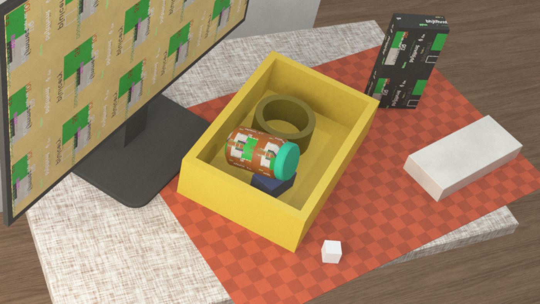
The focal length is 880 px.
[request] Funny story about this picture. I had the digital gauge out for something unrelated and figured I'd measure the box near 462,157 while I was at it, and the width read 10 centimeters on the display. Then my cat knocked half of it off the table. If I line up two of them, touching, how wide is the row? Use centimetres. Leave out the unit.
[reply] 20
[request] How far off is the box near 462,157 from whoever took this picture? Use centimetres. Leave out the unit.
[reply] 162.5
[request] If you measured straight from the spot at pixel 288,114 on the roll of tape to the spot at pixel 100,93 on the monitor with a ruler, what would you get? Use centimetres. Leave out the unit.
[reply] 43.6
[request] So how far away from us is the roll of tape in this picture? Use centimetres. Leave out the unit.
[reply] 163.4
